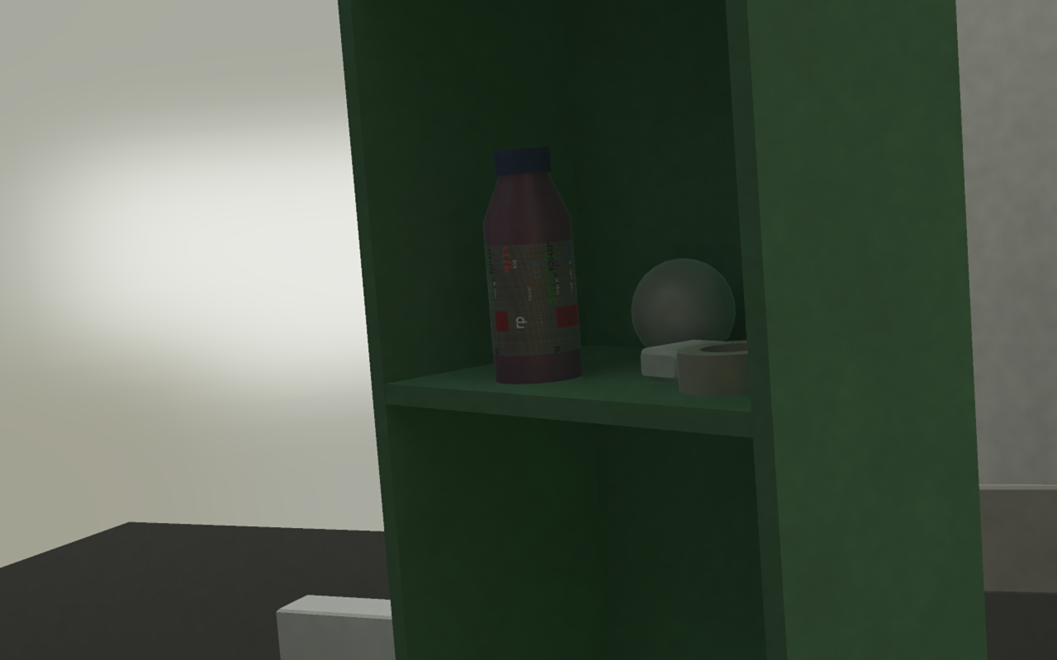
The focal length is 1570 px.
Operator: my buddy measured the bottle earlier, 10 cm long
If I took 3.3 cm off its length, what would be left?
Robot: 6.7 cm
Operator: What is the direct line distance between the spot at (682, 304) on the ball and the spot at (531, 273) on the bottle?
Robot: 6.7 cm
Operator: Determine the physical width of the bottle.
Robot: 3.7 cm
